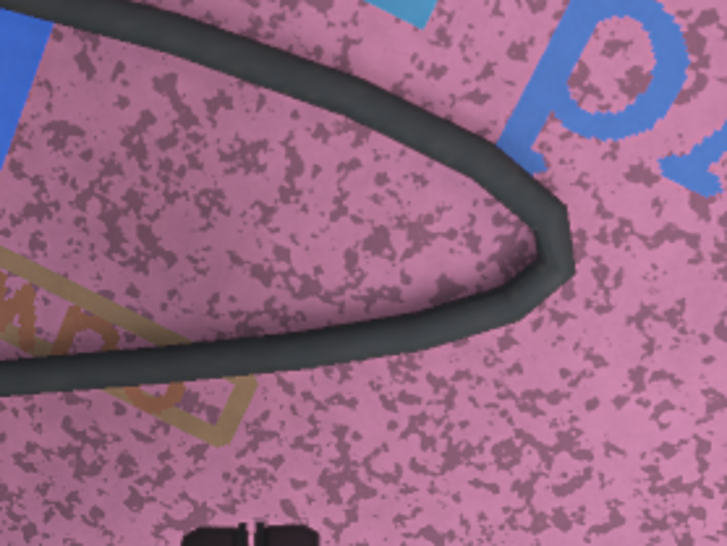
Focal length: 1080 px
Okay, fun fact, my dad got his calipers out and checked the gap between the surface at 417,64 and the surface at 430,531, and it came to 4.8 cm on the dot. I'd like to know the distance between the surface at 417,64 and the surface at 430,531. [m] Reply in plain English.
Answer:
A string stretched from the surface at 417,64 to the surface at 430,531 would measure 0.048 m.
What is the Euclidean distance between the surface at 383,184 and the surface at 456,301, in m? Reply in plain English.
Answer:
The segment joining the surface at 383,184 and the surface at 456,301 has a length of 0.013 m.
